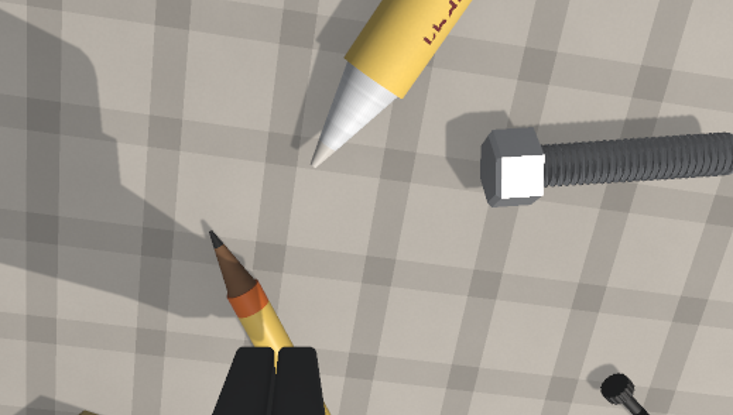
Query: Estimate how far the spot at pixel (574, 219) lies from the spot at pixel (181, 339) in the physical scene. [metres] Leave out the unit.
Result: 0.123
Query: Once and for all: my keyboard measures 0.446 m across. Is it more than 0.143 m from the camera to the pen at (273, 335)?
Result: yes
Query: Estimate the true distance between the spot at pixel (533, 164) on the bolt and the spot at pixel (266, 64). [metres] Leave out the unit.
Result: 0.075
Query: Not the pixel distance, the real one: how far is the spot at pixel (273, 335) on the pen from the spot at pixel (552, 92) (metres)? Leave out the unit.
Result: 0.104
